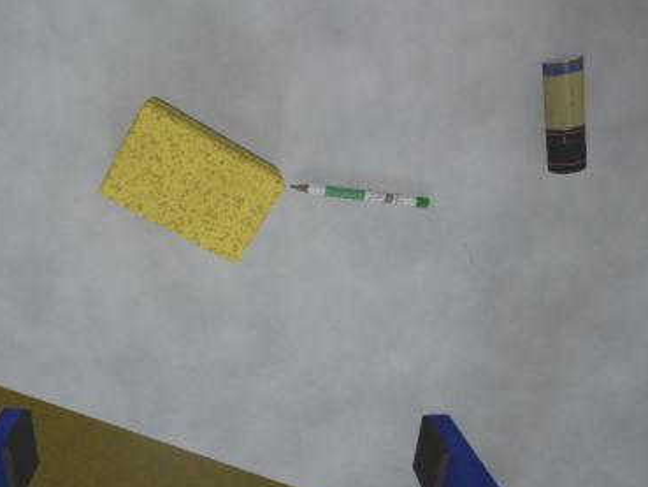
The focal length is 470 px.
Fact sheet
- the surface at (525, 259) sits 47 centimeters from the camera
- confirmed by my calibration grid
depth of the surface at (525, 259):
47 centimeters.
